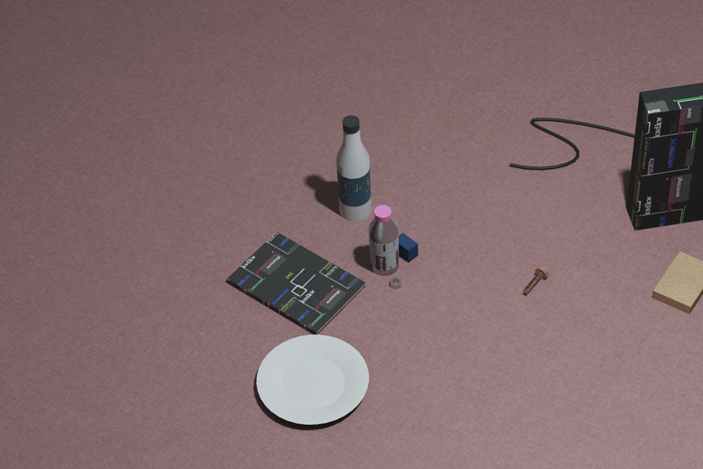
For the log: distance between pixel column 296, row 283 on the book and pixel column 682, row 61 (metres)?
0.95
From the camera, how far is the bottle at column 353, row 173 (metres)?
3.25
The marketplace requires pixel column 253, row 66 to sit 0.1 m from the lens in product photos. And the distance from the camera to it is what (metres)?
3.64
